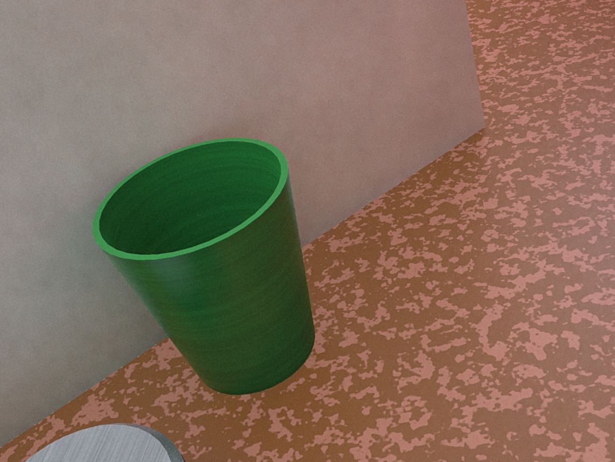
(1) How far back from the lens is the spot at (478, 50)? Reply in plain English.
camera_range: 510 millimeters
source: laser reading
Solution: According to the information above, 510 millimeters.
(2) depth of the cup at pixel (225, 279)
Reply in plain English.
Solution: It's 277 millimeters away.
